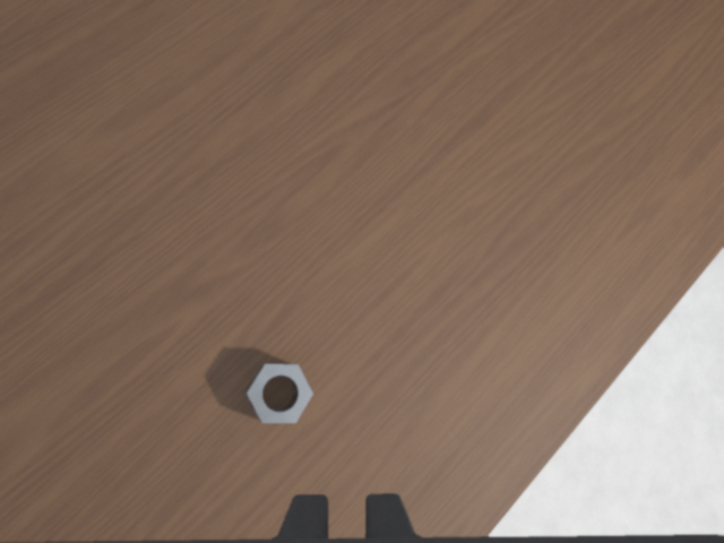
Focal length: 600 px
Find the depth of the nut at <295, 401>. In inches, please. I'd say 16.1 inches.
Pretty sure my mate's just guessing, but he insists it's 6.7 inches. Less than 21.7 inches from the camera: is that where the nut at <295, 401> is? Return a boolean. True
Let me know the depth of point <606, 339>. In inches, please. Roughly 19.9 inches from the viewpoint.
